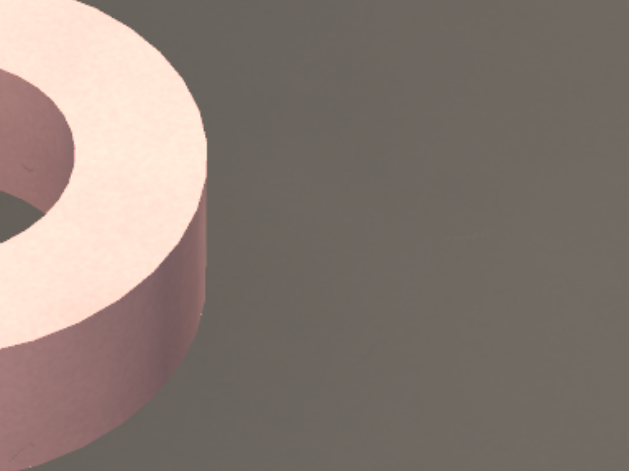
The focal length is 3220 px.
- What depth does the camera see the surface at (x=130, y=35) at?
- 36 cm.
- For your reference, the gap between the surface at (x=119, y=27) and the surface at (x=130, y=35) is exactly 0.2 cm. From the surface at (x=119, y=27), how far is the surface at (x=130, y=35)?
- 0.2 cm.
